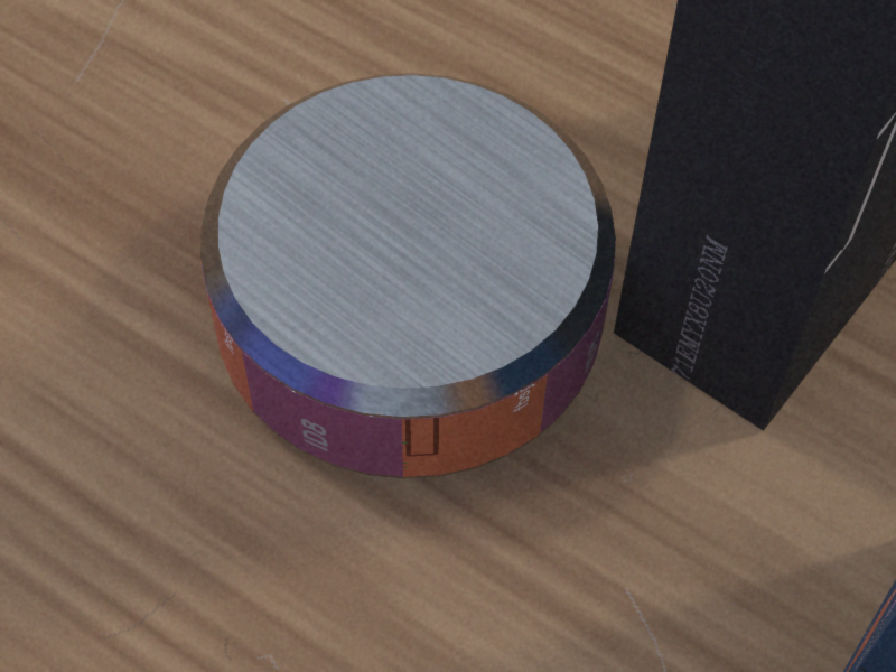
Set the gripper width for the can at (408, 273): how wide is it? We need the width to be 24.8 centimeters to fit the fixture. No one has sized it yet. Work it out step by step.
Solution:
Depth ≈ 32.2 cm
Opposite edges: (212, 314), (614, 234)
Apparent span = √((614 − 212)² + (314 − 234)²) = 410 px
Focal length ≈ 1600 px
True span = depth × apparent span ÷ focal length = 32.2 × 410 ÷ 1600 = 8.3 cm
